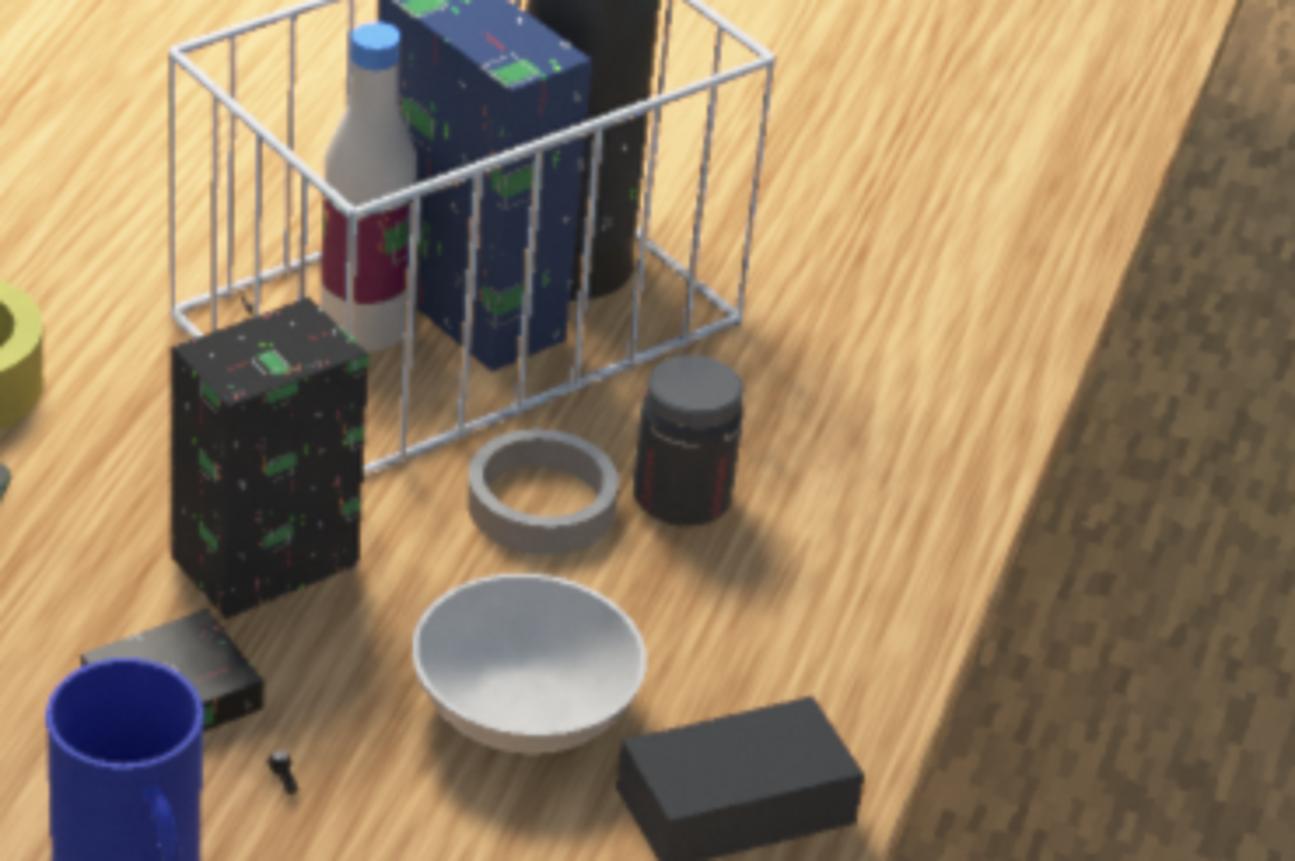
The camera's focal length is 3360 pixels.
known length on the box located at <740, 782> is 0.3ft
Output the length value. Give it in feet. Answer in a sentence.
The overall length of the box located at <740, 782> works out to 0.3ft.
